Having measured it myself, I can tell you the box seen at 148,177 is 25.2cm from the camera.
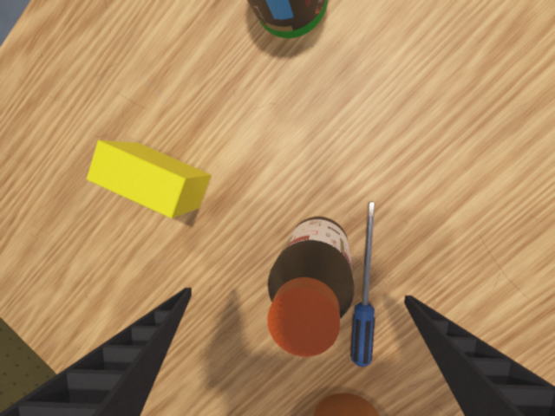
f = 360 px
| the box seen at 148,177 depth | 25.2cm |
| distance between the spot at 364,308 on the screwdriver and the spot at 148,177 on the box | 19.2cm |
